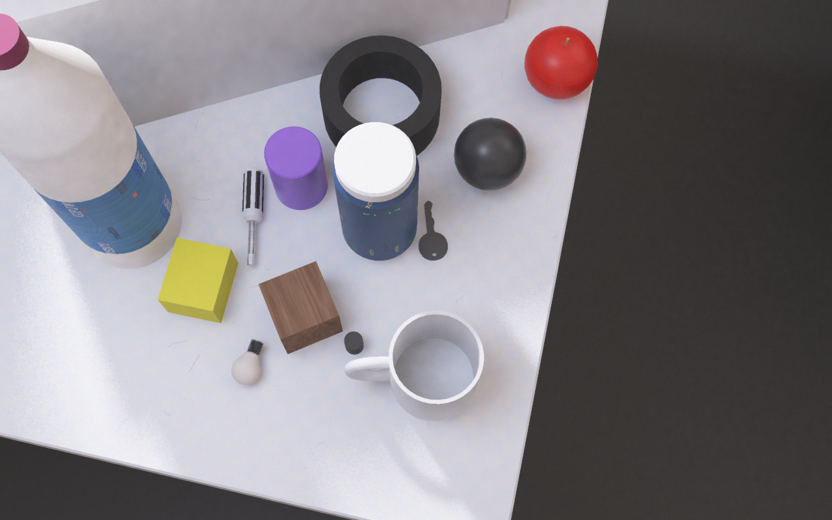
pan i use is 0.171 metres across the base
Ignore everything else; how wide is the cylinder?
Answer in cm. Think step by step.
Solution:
Distance ≈ 80.7 cm
Opposite edges: (270, 175), (323, 160)
Apparent size = √((323 - 270)² + (175 - 160)²) = 55 px
Focal length ≈ 950 px
Physical size = distance × apparent size / focal length = 80.7 × 55 / 950 = 4.7 cm
